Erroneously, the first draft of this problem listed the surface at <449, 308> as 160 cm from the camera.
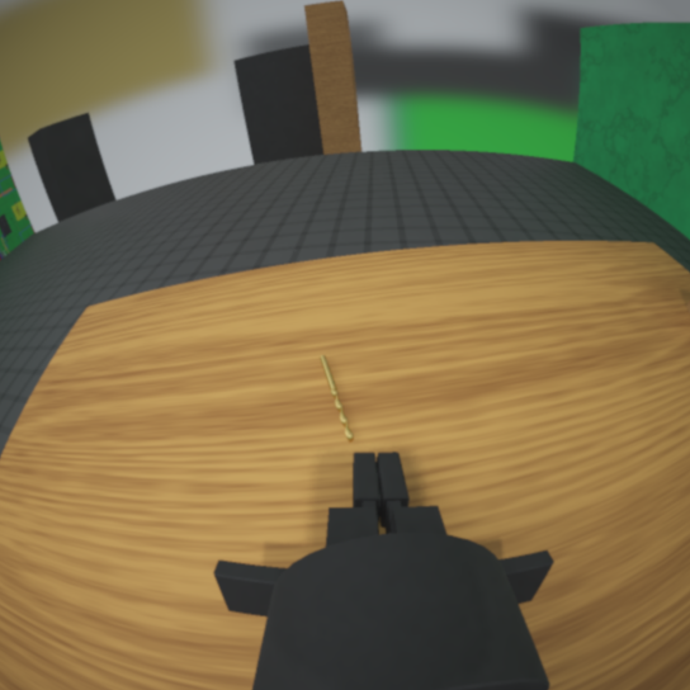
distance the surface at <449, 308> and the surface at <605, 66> About 71 cm.
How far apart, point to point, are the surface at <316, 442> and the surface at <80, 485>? About 15 cm.
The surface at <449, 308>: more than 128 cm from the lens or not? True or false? False.
